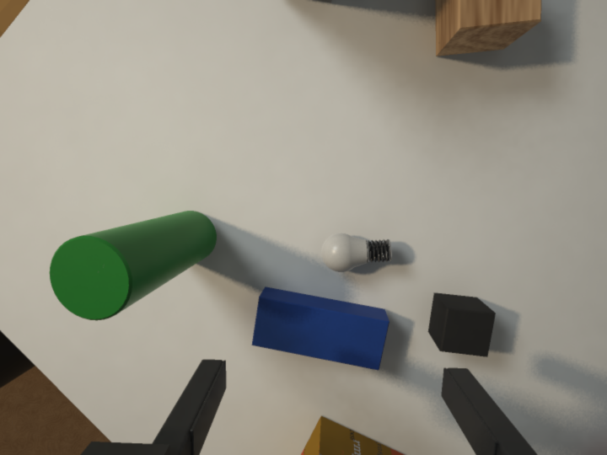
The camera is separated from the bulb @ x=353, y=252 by 17 centimetres.
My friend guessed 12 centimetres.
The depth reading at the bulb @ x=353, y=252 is 17 centimetres.
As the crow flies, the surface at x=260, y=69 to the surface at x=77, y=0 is 10 centimetres.
